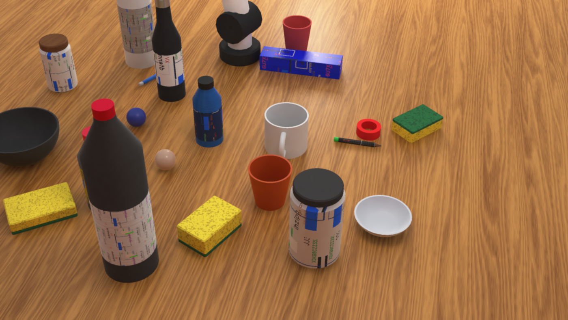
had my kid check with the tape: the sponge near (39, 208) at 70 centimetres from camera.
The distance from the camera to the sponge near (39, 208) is 70 centimetres.
